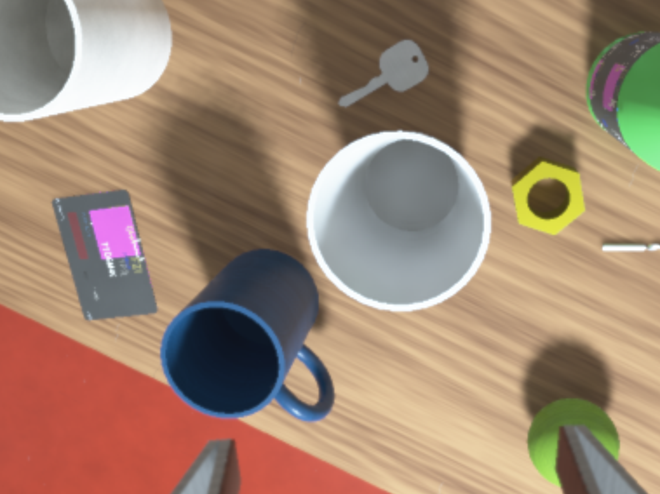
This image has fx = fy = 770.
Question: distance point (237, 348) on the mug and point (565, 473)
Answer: 403 millimeters

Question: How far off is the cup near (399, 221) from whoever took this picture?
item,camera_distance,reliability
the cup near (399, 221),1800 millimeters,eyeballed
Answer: 481 millimeters

